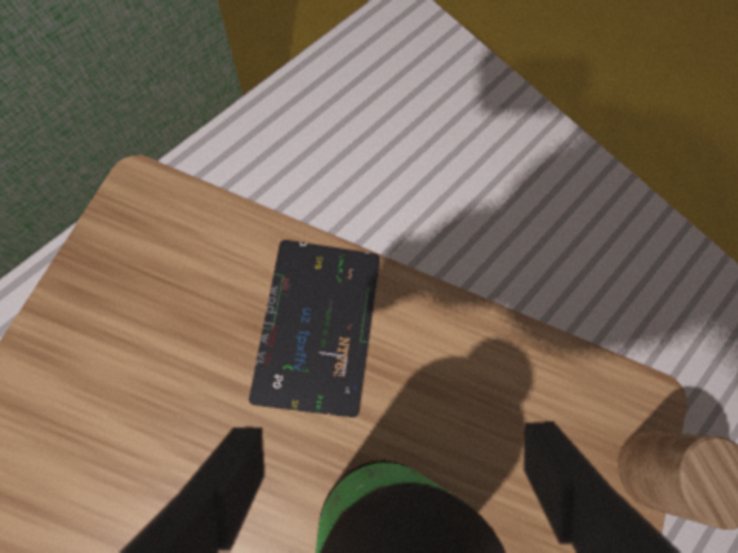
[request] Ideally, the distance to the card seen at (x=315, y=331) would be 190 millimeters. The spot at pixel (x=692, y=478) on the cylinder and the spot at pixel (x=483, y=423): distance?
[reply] 92 millimeters
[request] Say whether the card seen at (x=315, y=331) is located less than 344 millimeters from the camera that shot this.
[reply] Yes
